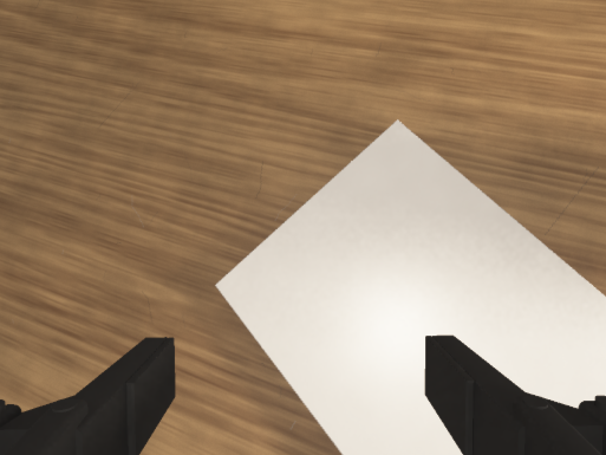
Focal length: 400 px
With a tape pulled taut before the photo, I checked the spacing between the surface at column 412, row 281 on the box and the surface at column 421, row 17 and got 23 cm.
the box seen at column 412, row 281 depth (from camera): 26.9 cm
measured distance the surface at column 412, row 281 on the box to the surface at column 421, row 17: 23 cm
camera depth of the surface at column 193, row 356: 31.2 cm
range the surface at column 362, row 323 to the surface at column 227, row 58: 27 cm
